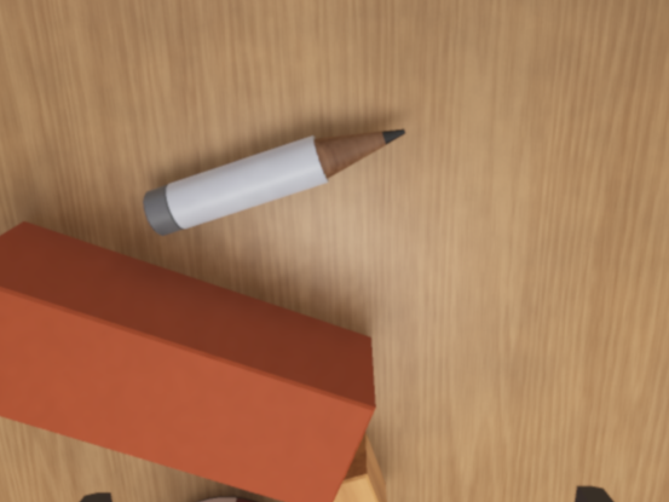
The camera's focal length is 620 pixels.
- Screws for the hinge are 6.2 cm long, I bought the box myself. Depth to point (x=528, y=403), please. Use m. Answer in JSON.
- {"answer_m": 0.286}
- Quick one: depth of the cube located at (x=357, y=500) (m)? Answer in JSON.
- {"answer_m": 0.268}
